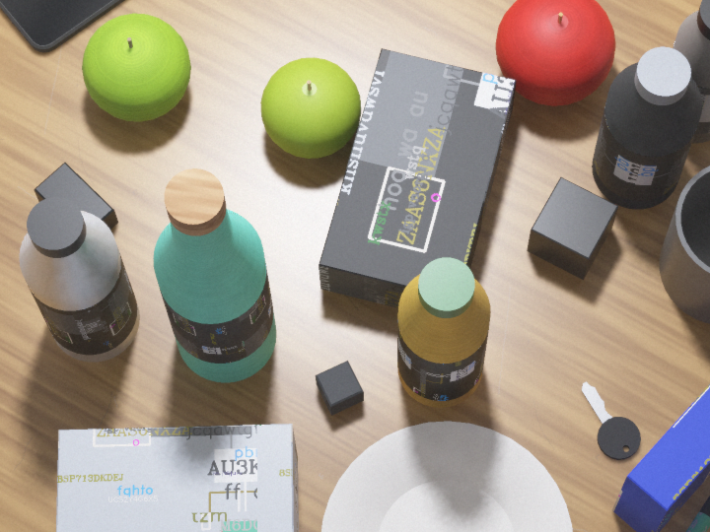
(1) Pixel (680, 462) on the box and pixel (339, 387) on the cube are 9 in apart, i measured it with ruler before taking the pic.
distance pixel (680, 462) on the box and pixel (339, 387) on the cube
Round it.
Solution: 9 in
